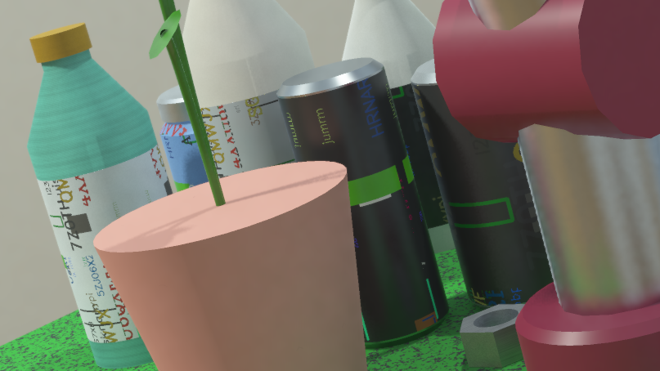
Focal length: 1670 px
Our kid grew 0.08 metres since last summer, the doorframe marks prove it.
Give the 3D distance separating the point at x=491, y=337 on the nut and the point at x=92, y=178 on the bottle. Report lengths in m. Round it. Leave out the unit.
0.25
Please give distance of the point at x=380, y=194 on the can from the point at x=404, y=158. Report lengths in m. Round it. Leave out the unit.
0.02
